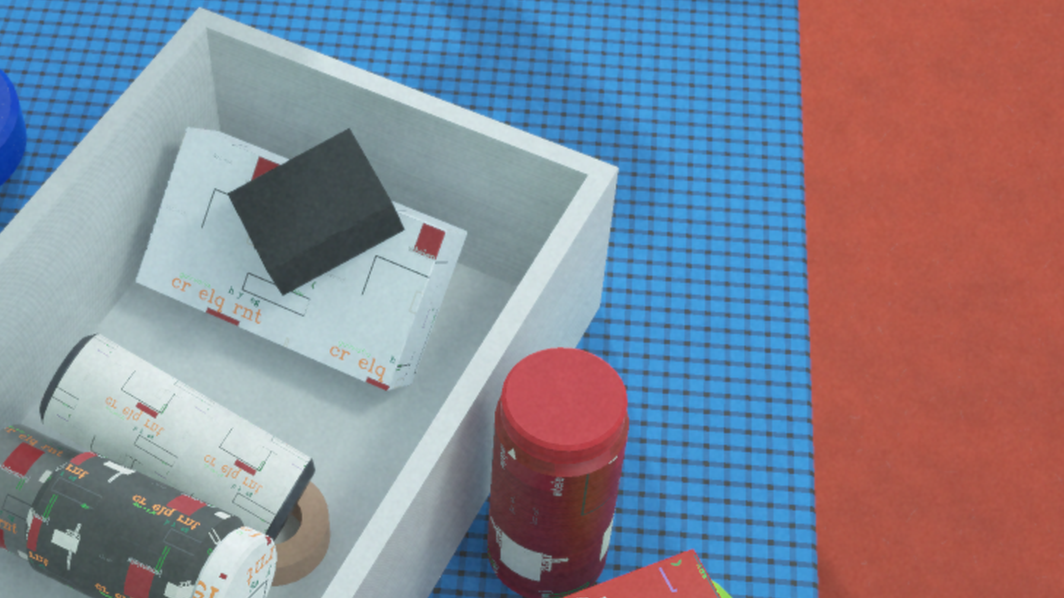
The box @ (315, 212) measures 73 mm across.
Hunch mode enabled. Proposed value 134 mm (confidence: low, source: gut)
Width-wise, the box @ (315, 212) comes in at 73 mm.
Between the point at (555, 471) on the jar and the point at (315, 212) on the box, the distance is 210 mm.
